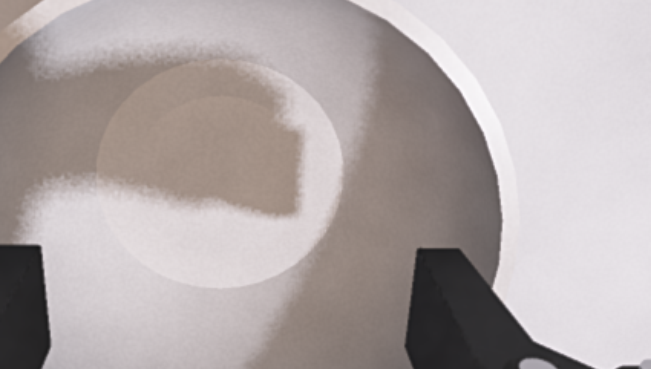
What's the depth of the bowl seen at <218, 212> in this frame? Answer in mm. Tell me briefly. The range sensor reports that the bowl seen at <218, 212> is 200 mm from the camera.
The bowl seen at <218, 212> is at a depth of 200 mm.
